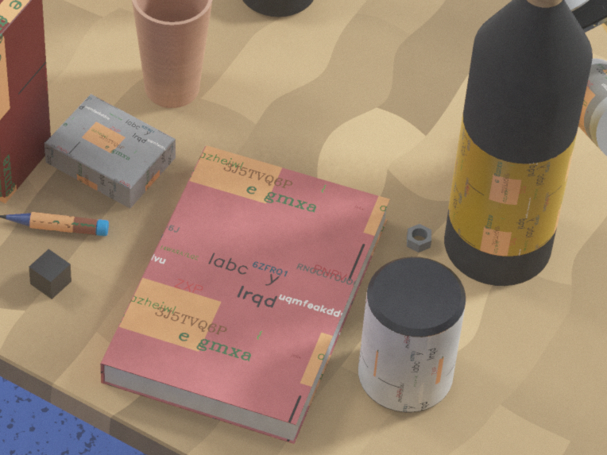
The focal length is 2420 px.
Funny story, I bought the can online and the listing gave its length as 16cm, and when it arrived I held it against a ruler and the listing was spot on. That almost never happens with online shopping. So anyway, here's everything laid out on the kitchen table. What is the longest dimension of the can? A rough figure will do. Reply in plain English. The longest visible dimension of the can is 16cm.
